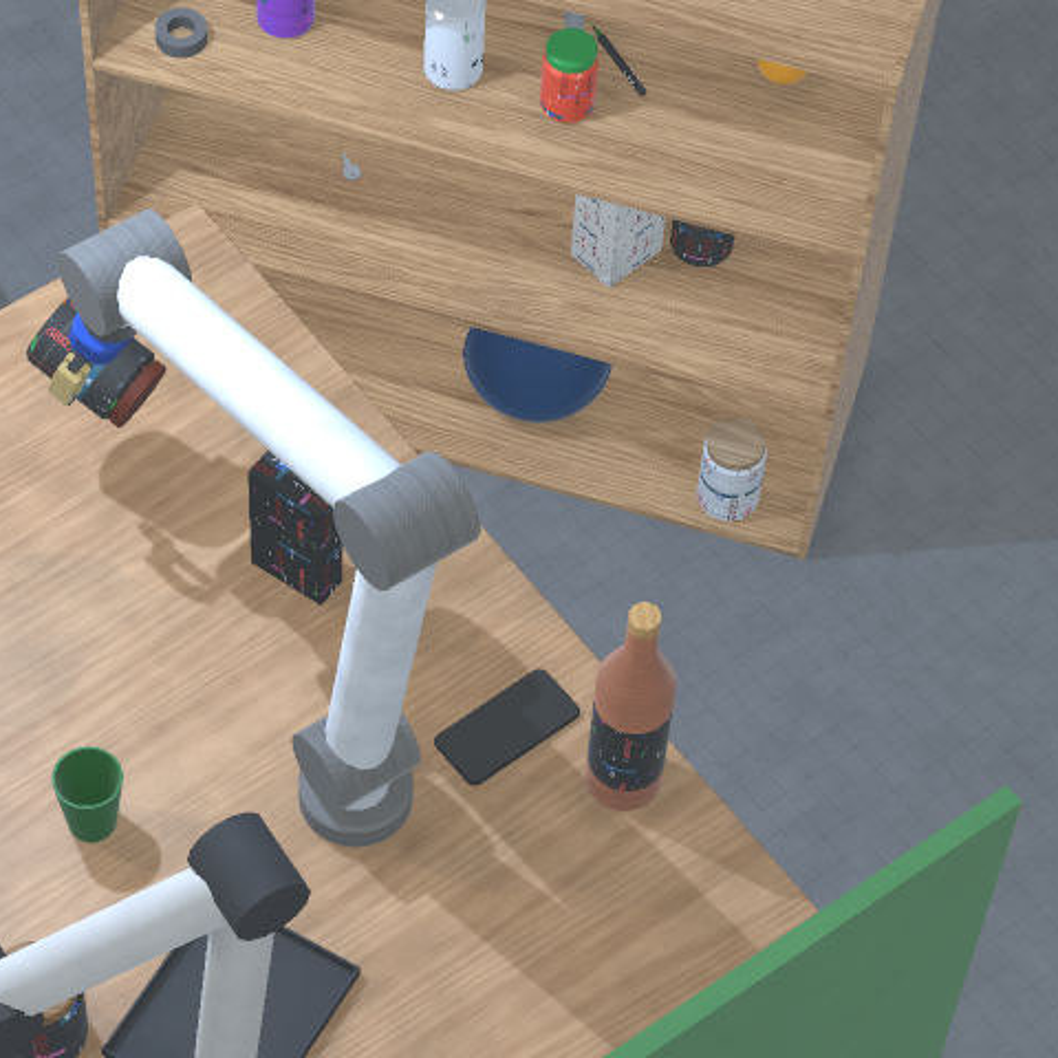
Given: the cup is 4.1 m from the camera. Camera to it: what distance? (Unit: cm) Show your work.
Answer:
Depth ≈ 410.0 cm (from the question)
So the depth is 410.0 cm.
